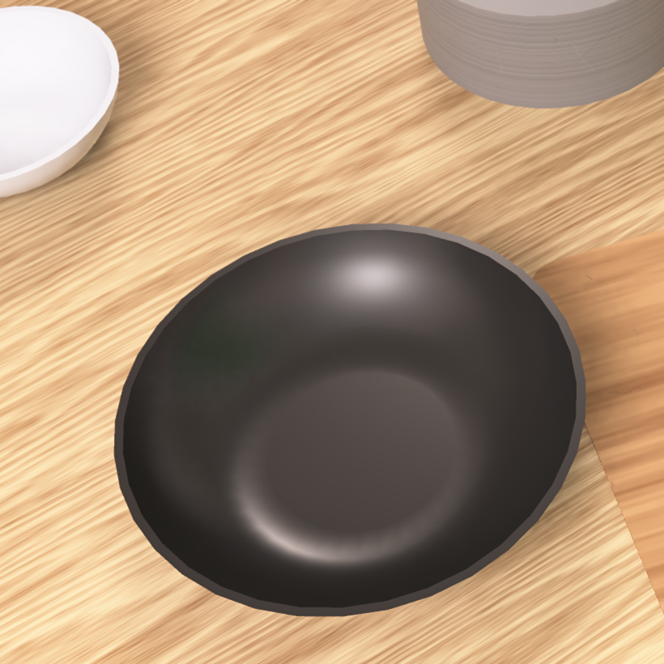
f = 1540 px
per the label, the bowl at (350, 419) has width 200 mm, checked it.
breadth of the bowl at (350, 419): 200 mm
